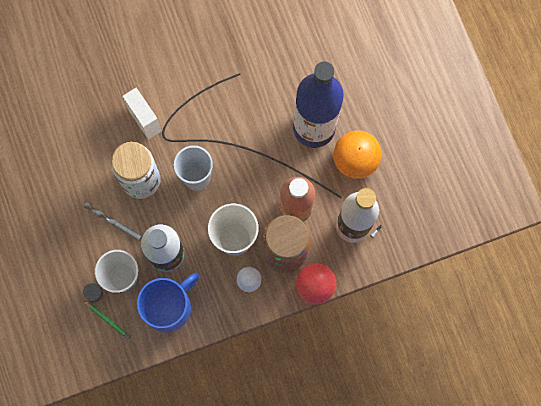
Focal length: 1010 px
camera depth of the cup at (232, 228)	5.8ft.
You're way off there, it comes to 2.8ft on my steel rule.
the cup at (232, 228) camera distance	2.8ft.
